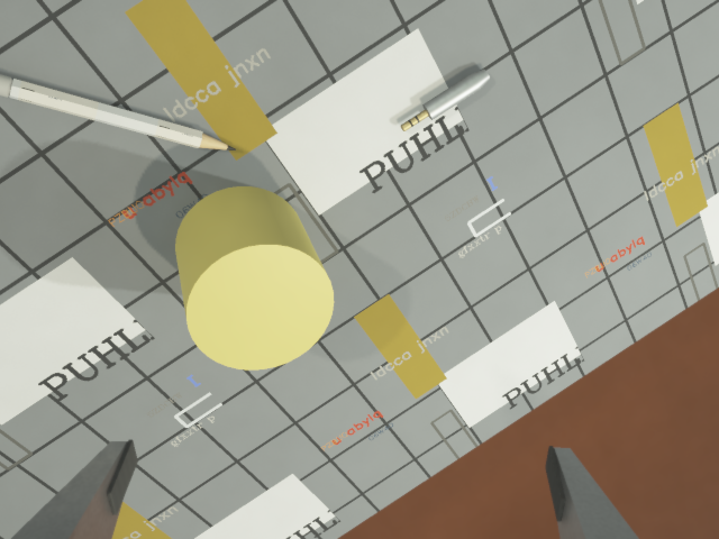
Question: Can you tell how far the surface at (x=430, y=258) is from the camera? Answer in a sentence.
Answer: The surface at (x=430, y=258) has a depth from the camera of 387 millimetres.

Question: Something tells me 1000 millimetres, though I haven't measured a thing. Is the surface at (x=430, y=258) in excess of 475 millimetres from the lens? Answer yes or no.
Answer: No.

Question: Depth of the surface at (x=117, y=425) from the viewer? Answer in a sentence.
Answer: The camera sees the surface at (x=117, y=425) at a depth of 383 millimetres.

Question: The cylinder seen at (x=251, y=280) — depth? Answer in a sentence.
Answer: The cylinder seen at (x=251, y=280) sits 296 millimetres from the camera.

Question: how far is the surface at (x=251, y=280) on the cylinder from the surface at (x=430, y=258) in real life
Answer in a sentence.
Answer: Between the surface at (x=251, y=280) on the cylinder and the surface at (x=430, y=258), the distance is 121 millimetres.

